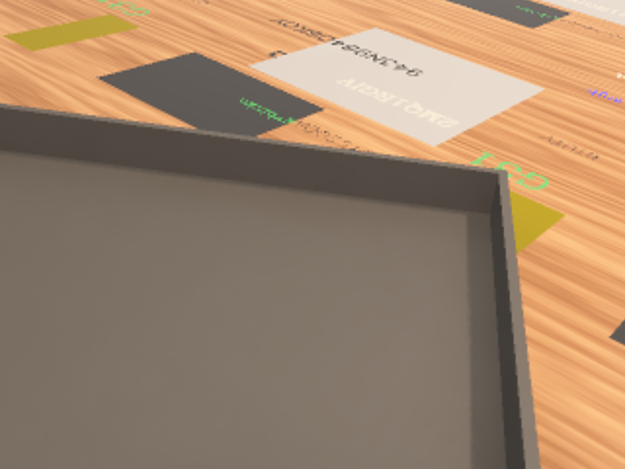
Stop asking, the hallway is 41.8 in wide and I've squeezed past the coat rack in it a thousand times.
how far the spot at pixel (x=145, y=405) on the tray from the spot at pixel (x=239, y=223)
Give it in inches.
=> 2.9 in.
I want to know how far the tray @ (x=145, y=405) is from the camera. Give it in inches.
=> 6.4 in.
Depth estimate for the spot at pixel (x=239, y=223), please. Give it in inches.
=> 8.8 in.
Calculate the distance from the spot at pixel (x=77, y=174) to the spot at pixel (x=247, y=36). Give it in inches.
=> 6 in.
